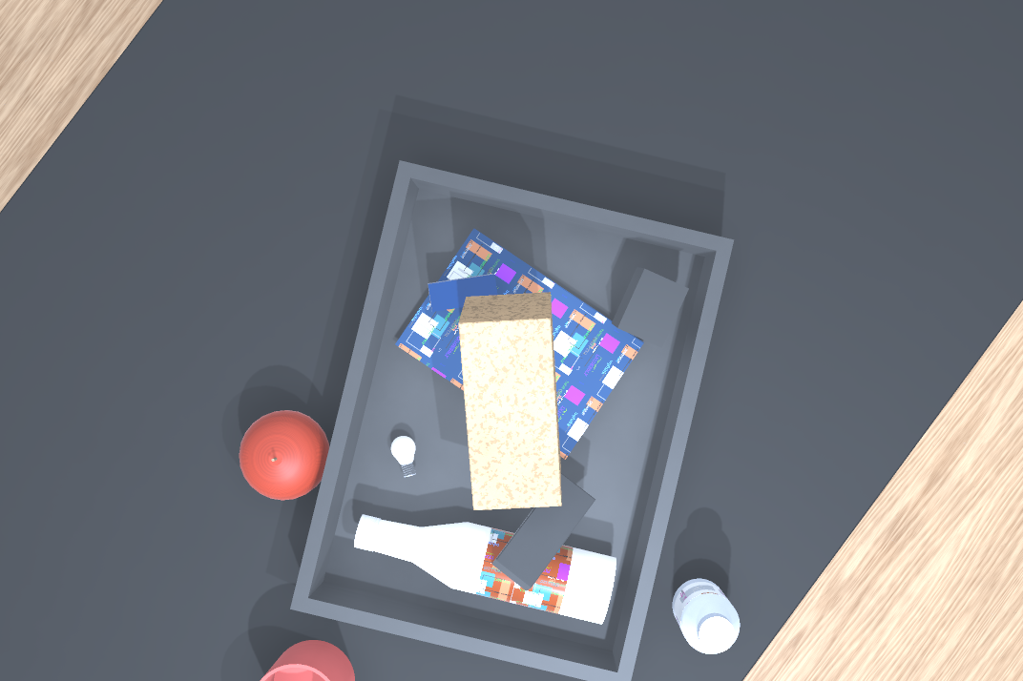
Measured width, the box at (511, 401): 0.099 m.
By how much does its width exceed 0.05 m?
0.049 m
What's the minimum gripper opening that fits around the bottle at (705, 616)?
Roughly 0.064 m
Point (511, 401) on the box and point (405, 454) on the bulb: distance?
Roughly 0.235 m
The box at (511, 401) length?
Roughly 0.236 m
